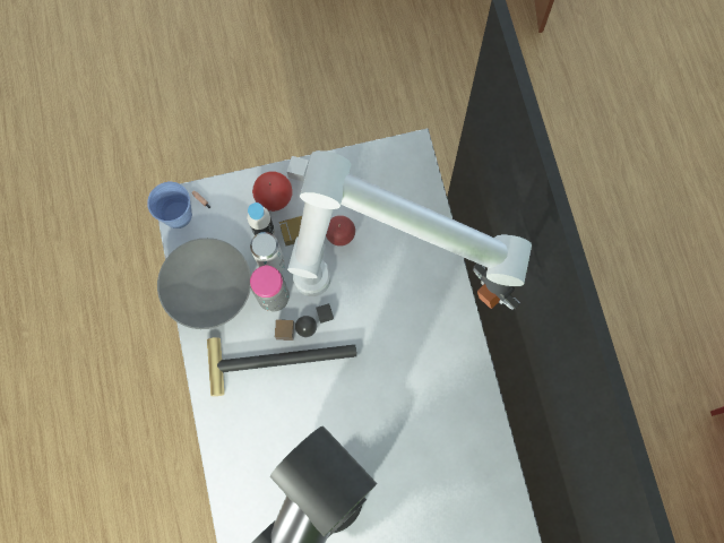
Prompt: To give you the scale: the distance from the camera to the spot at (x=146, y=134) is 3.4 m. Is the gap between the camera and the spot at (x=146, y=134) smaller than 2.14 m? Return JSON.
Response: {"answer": false}

